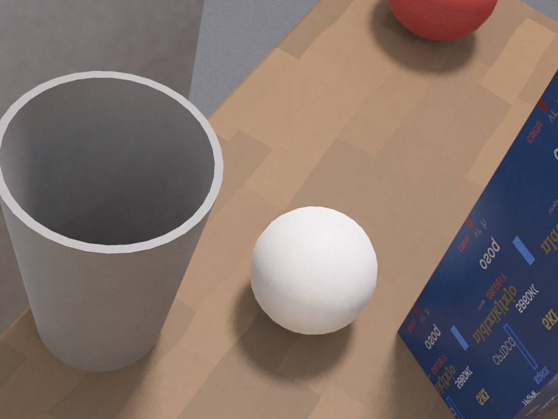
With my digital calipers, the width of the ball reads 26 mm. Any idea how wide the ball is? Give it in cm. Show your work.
Physical span = 2.6 cm, as given
So the width is 2.6 cm.
